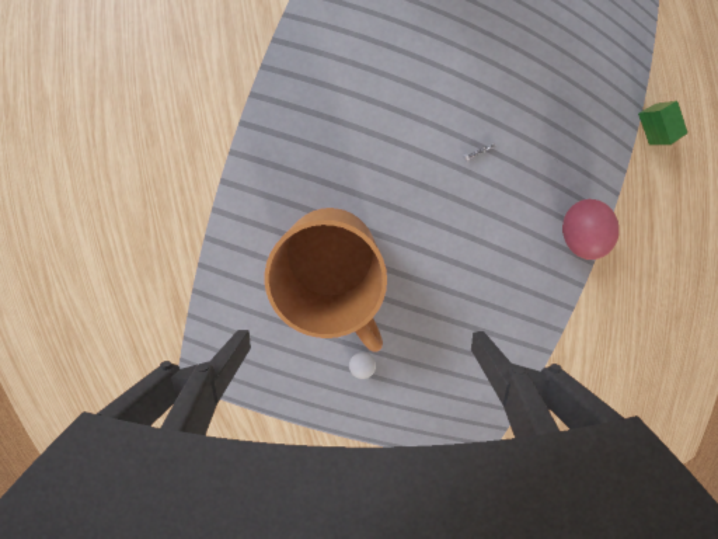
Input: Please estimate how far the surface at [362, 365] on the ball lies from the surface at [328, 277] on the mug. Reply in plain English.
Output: Estimated: 8.5 cm.
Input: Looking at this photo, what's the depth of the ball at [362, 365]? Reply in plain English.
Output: Its depth is about 32 cm.
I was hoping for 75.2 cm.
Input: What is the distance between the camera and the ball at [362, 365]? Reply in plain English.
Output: I'd say 32 cm.
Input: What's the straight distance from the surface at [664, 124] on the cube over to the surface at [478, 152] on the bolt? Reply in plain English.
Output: The distance is about 21.4 cm.
